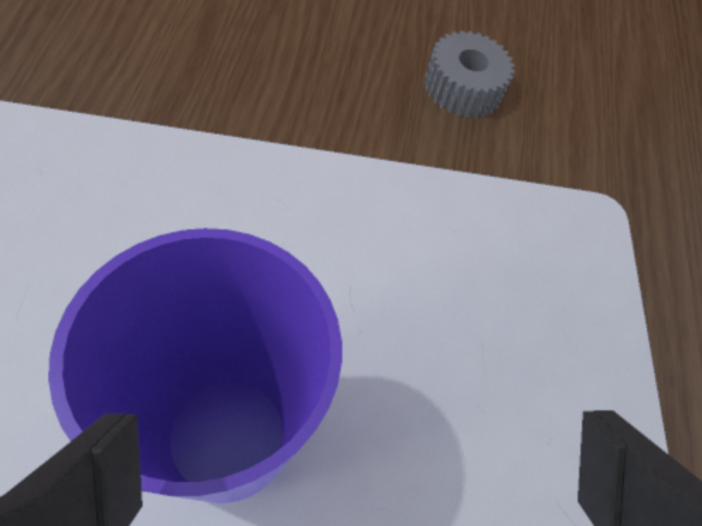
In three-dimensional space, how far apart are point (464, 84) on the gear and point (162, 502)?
Measured point to point, point (464, 84) on the gear and point (162, 502) are 24.8 cm apart.

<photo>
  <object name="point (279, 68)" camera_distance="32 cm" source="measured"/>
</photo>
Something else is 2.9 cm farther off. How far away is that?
Going by the figure you gave, it's 34.9 cm.

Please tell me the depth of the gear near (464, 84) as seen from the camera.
The camera is separated from the gear near (464, 84) by 30.4 cm.

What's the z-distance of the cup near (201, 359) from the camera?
The cup near (201, 359) has a depth from the camera of 20.7 cm.

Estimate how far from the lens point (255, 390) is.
The distance from the camera to point (255, 390) is 22.8 cm.

